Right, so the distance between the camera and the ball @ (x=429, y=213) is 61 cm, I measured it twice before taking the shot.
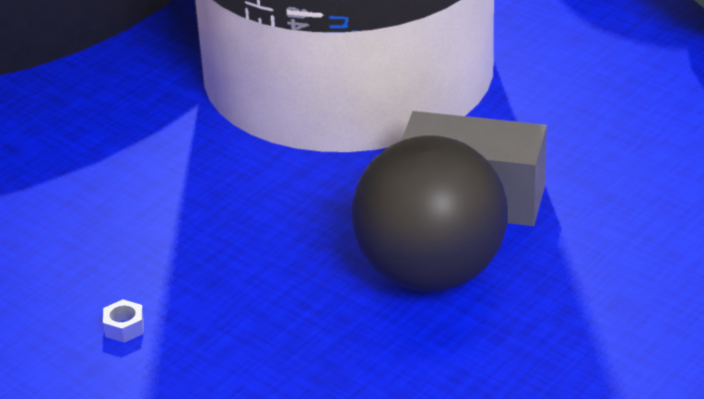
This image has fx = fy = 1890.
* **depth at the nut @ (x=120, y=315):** 64 cm
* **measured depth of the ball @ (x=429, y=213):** 61 cm
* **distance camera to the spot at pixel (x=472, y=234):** 61 cm
